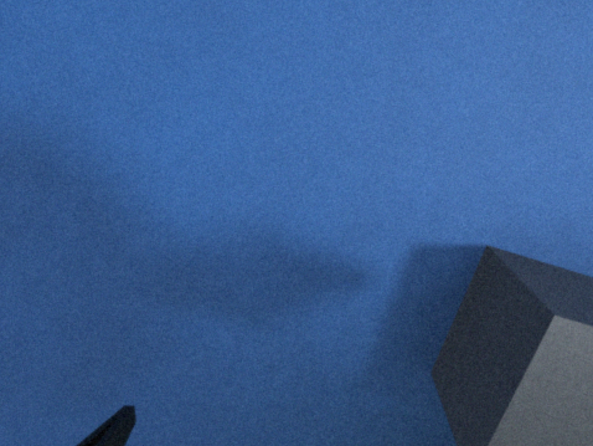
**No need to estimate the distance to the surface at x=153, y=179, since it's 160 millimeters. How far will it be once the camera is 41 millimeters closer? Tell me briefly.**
That comes to 119 millimeters.

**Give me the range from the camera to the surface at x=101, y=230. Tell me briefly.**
The surface at x=101, y=230 has a depth from the camera of 166 millimeters.

